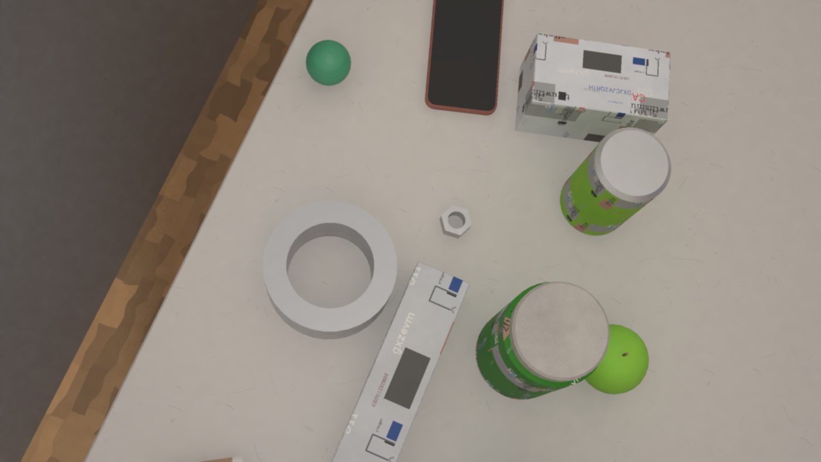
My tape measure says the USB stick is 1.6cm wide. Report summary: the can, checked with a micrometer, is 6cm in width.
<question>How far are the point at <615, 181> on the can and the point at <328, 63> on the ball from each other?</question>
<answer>27cm.</answer>
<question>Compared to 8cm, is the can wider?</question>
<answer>No.</answer>
